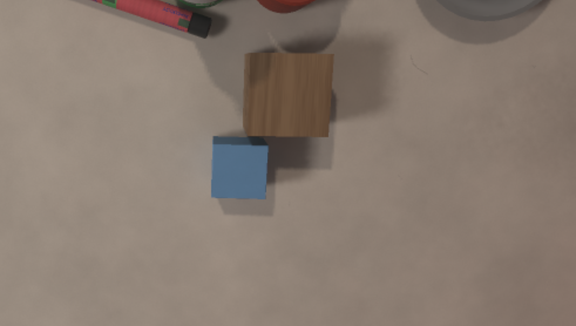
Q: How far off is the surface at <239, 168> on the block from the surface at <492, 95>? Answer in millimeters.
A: 182
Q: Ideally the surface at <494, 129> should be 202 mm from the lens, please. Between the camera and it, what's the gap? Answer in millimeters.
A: 371
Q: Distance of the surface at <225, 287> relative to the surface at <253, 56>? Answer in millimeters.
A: 174
